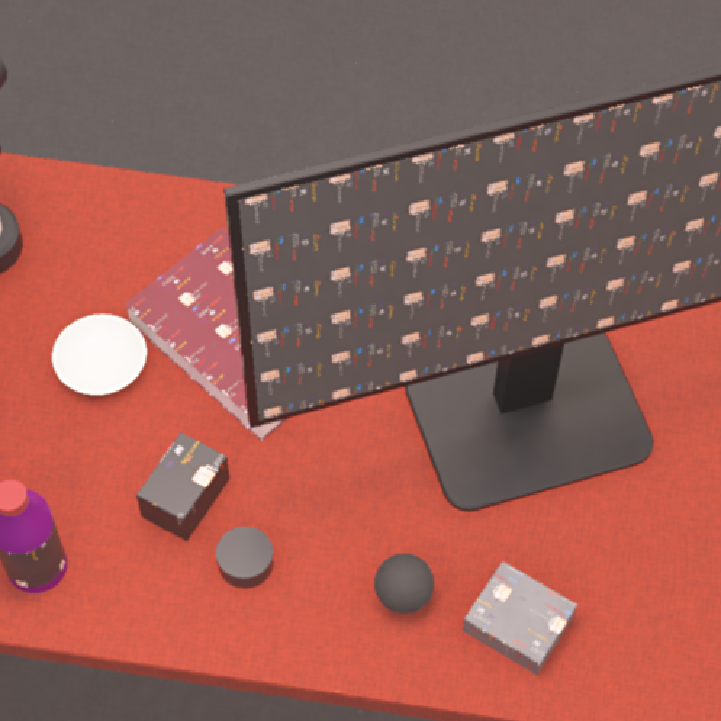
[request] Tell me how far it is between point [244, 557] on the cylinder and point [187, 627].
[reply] 0.08 m
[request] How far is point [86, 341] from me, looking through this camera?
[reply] 1.73 m
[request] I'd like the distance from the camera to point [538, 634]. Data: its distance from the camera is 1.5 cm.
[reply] About 1.54 m, going by the photo. Is 1.5 cm a typo?
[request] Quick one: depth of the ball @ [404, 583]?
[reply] 1.54 m
